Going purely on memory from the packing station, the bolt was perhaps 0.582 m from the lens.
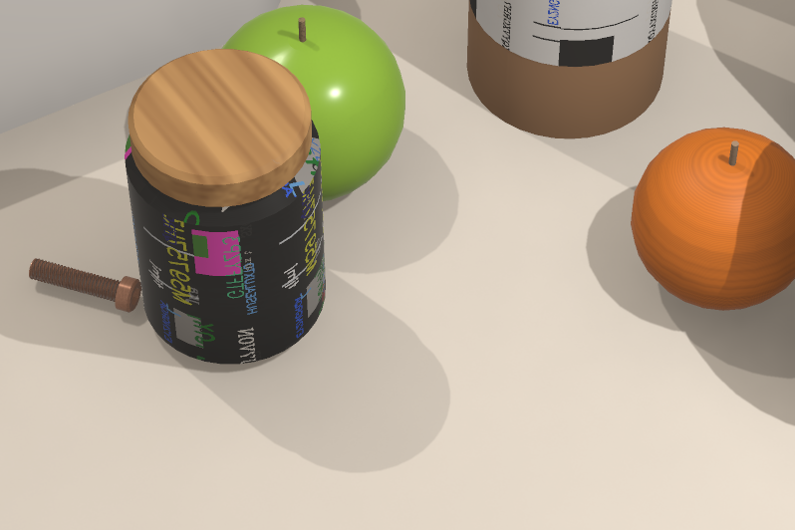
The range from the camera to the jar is 0.802 m.
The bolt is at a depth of 0.884 m.
